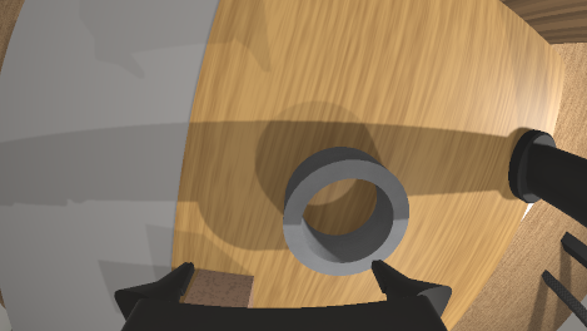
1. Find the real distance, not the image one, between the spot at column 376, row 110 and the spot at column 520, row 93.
19.1 centimeters.
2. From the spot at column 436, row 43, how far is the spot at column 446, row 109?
6.5 centimeters.
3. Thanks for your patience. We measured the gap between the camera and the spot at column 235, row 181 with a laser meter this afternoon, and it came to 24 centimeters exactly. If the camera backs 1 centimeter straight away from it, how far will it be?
25 centimeters.
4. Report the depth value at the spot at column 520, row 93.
21.5 centimeters.
